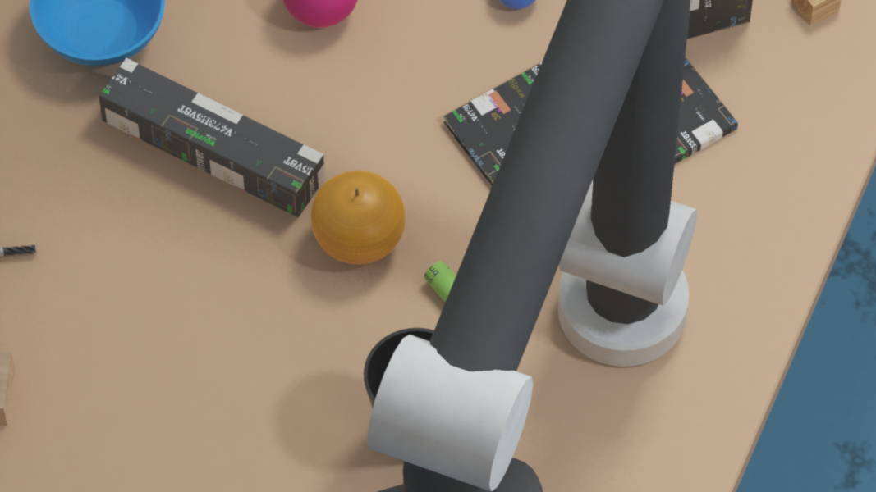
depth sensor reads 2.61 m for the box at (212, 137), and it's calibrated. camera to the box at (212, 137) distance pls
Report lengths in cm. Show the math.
Distance from the camera ≈ 261.0 cm, as given
Answer: 261.0 cm
